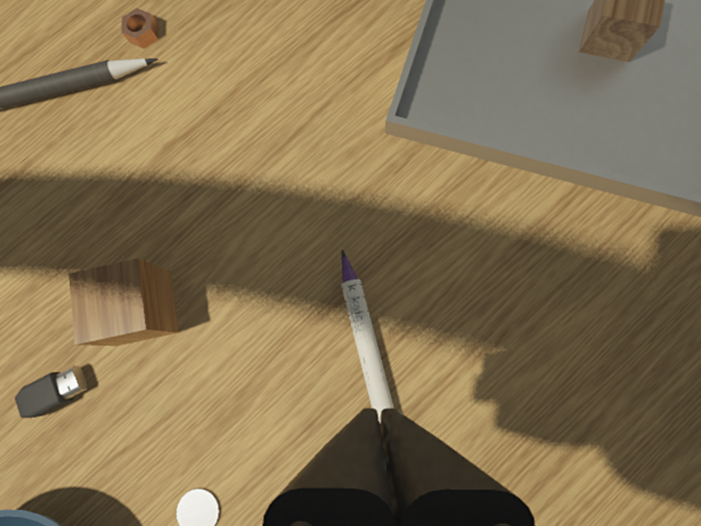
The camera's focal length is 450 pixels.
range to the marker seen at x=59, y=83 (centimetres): 27.4
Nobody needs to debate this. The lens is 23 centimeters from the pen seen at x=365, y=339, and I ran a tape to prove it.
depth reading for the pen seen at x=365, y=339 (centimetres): 23
